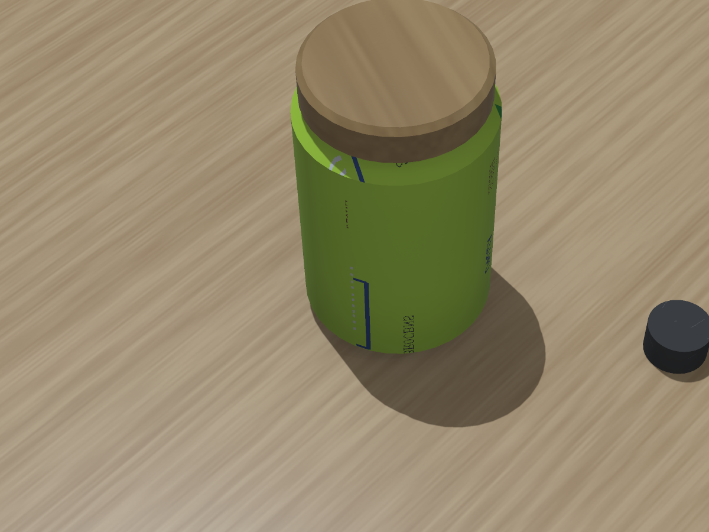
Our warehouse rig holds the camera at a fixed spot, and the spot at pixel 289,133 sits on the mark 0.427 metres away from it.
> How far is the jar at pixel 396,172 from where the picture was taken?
Approx. 0.321 metres
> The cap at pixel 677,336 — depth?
Approx. 0.365 metres
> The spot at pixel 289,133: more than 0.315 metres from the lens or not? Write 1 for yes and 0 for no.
1
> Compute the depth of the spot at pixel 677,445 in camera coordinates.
Approx. 0.356 metres
